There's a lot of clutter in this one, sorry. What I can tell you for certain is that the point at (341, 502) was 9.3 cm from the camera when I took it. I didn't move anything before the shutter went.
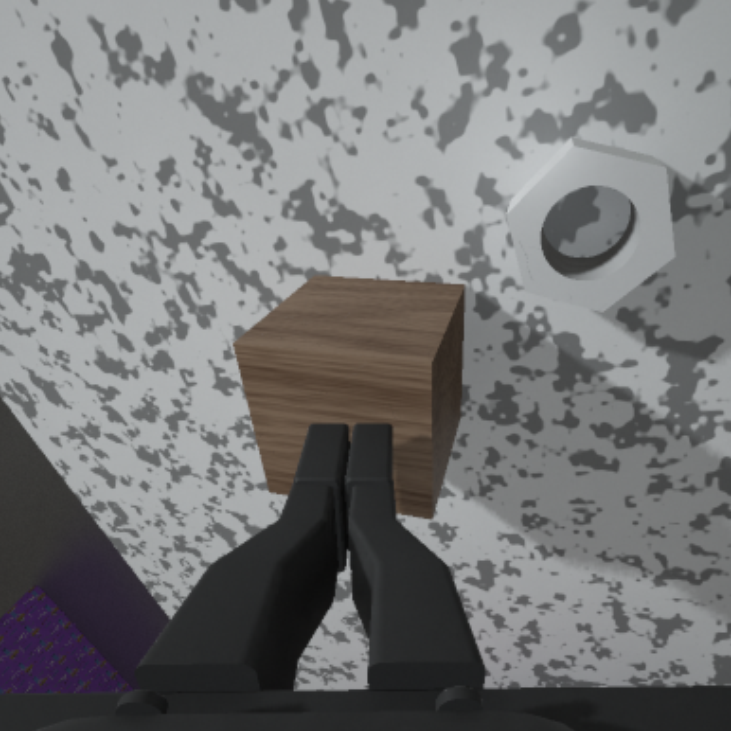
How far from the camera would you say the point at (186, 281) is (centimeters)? 16.7 cm
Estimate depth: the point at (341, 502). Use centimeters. 9.3 cm
